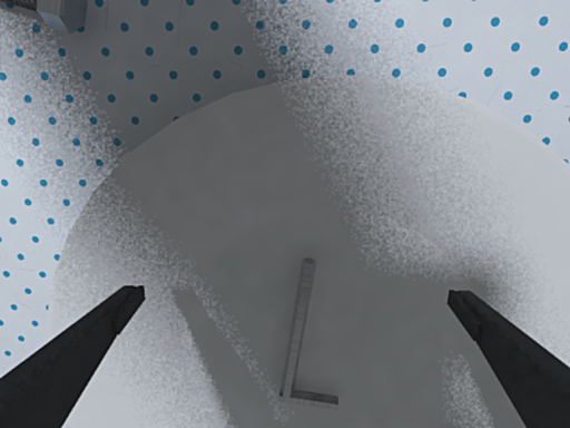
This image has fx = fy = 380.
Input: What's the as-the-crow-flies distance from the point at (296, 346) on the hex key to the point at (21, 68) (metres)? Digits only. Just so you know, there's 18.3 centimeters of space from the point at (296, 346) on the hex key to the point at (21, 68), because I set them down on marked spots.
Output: 0.183
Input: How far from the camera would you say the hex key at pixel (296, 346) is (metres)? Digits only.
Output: 0.194
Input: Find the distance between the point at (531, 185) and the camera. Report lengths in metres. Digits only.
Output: 0.155
